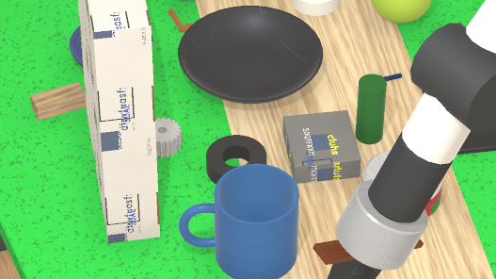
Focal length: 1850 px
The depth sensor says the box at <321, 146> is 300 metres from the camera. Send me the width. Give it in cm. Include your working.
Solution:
300 metres can't be right, so I'll go by the picture.
Depth ≈ 199.4 cm
Edges: (286, 150), (355, 143)
Size in the image = sqrt((355 - 286)^2 + (150 - 143)^2) = 69 px
Physical size = depth * size in the image / focal length = 199.4 * 69 / 1850 = 7.4 cm
